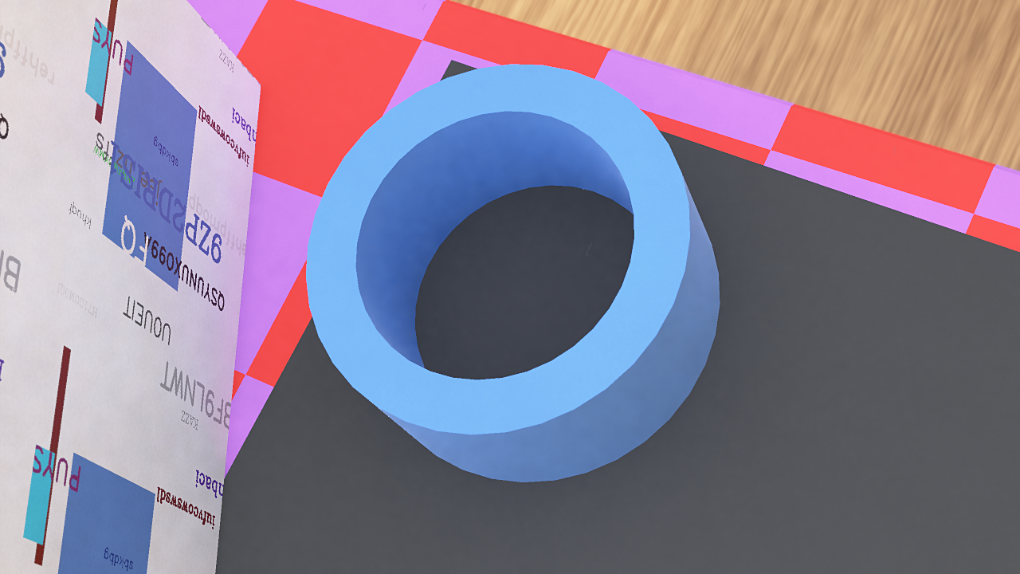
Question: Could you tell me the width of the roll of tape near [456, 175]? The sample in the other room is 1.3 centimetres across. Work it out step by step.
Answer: Distance ≈ 43.0 cm
Edge pixels: (362, 136), (682, 402)
Size in the image = √((682 - 362)² + (402 - 136)²) = 416 px
Focal length ≈ 1570 px
Real size = distance × size in the image / focal length = 43.0 × 416 / 1570 = 11.4 cm
